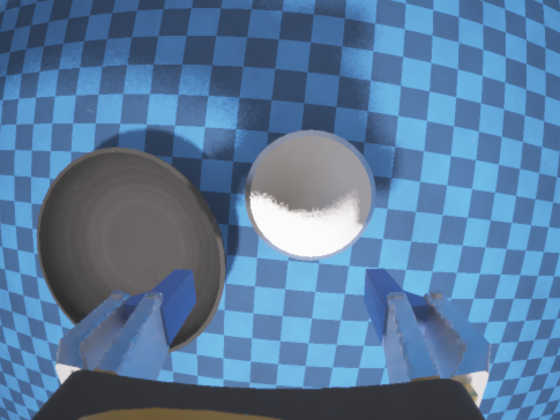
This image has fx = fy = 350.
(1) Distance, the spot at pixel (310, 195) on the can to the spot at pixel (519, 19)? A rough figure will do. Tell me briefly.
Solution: Just about 25 centimeters.
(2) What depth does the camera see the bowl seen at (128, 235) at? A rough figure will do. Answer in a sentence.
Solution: I'd estimate 26 centimeters.
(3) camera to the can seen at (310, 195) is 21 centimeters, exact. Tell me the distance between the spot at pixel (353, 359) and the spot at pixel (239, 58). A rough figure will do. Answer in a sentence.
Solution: It comes to 25 centimeters.
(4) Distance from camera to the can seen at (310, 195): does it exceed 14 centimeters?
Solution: yep
